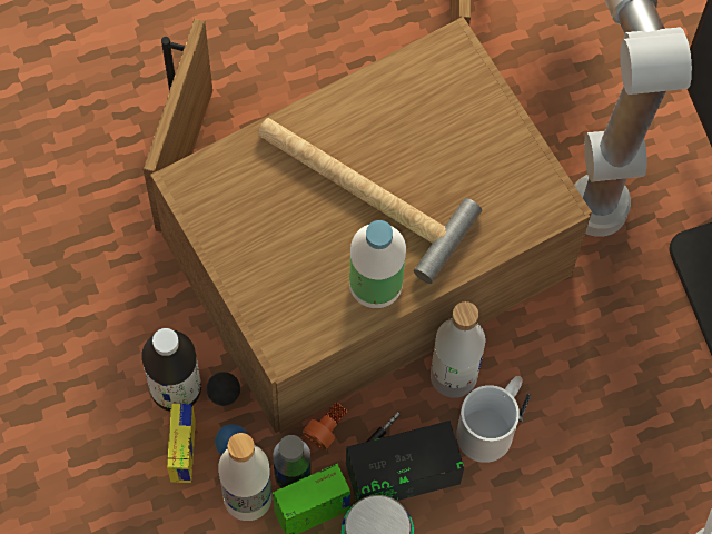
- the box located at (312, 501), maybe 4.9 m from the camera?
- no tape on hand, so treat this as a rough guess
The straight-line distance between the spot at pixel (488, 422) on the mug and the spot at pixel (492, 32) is 0.55 m.
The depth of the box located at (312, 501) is 2.44 m.
